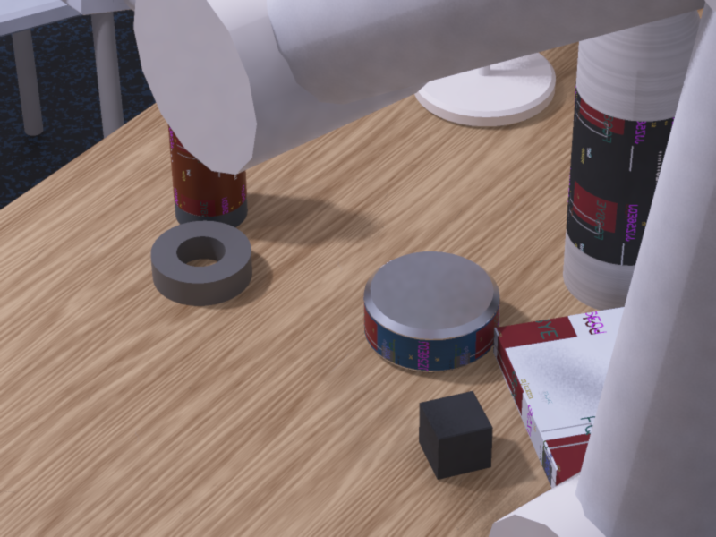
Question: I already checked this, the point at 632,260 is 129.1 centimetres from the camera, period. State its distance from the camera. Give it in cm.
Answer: 129.1 centimetres

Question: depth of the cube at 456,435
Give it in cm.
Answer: roughly 118.5 centimetres

